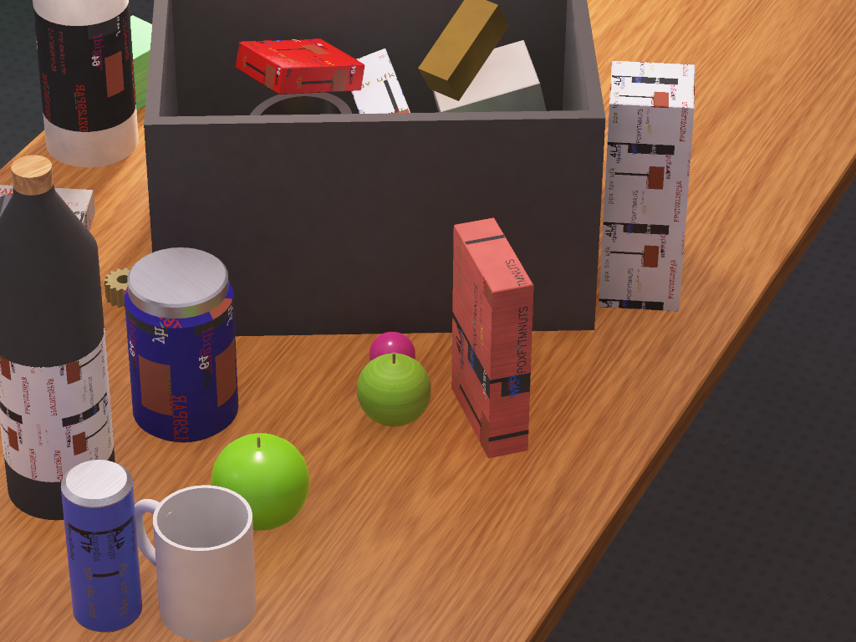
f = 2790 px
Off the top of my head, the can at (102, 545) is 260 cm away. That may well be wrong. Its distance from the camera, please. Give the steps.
True size: about 5.2 cm
Opposite edges: (67, 549), (137, 542)
Apparent size = sqrt((137 - 67)^2 + (549 - 542)^2) = 70 px
Distance from the camera = focal length * true size / apparent size = 2790 * 5.2 / 70 = 207.3 cm
